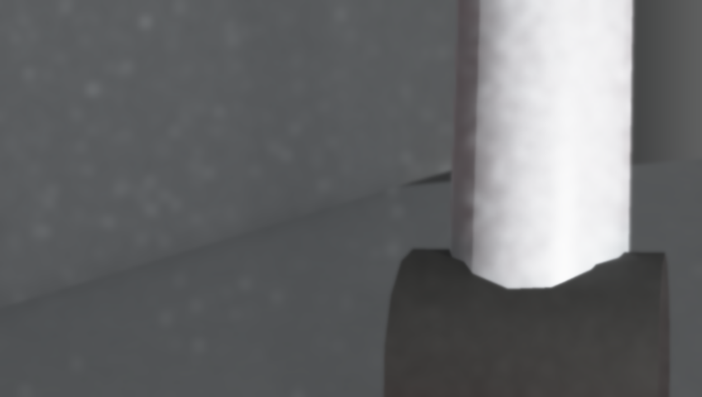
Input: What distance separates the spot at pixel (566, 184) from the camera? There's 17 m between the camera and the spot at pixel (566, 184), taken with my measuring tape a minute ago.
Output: Roughly 17.4 in. The 17 m figure must have the wrong number or unit.
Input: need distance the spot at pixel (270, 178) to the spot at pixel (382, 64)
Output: 28 in
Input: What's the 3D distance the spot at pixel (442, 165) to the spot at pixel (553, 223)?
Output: 191.1 in
